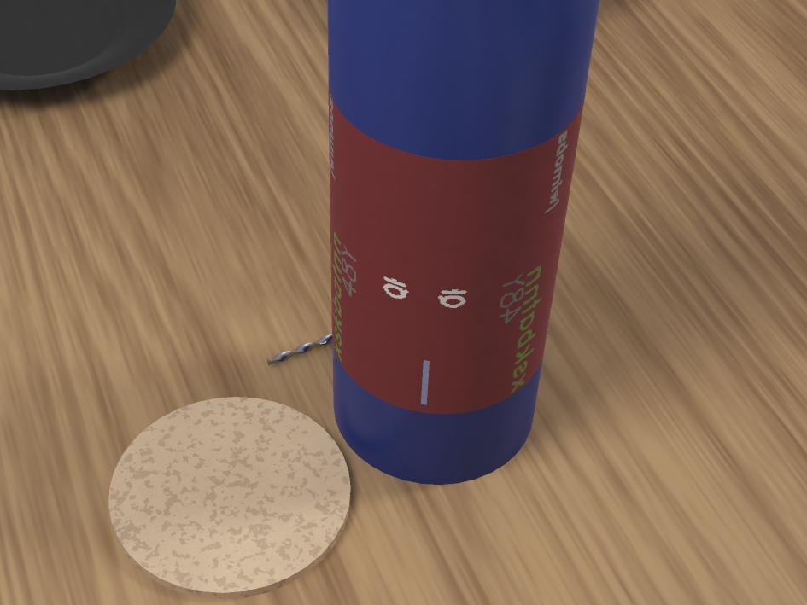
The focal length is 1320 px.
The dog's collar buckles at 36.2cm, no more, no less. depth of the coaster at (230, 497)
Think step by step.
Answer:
True span ~ 8.5 cm
Endpoints: (109, 497), (349, 497)
Span in pixels = 349 - 109 = 240 px
Depth = focal length * true span / span in pixels = 1320 * 8.5 / 240 = 46.8 cm
